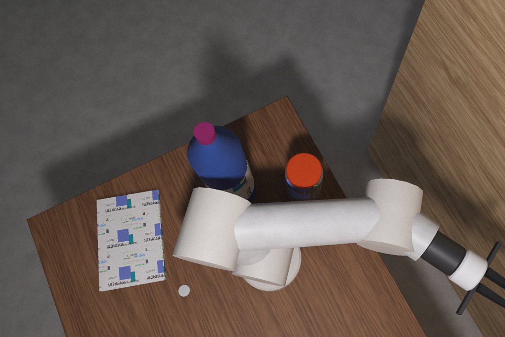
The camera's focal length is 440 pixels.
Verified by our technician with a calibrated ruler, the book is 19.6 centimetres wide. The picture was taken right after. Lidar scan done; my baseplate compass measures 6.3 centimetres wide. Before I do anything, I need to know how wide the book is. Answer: 19.6 centimetres wide.
